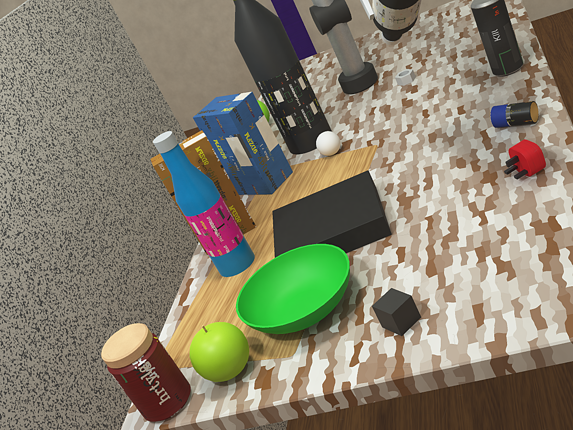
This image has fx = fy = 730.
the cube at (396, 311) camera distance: 32in
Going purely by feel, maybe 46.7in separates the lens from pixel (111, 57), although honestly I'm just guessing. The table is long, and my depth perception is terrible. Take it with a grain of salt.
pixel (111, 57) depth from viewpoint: 68.9in
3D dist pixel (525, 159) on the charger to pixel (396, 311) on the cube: 11.6in
